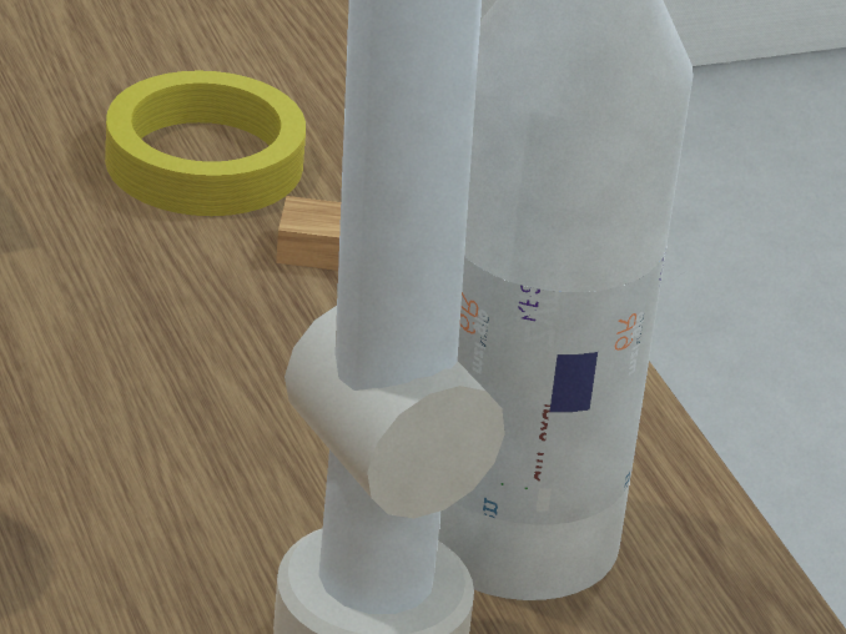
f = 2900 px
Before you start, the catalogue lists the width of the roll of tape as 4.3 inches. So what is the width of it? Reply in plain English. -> The answer is 4.3 inches.
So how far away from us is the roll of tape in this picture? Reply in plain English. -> The camera is 62 inches from the roll of tape.
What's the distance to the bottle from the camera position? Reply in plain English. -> 48.1 inches from the camera.
